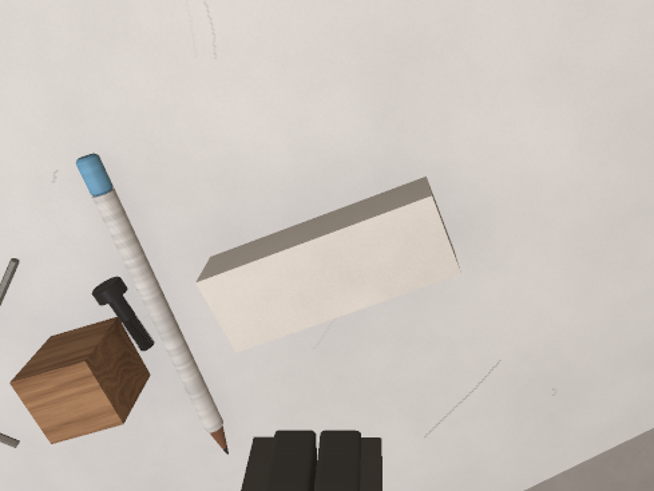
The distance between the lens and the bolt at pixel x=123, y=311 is 23.4 centimeters.
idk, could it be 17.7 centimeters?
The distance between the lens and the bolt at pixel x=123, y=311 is 23.4 centimeters.
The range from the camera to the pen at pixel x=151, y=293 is 23.1 centimeters.
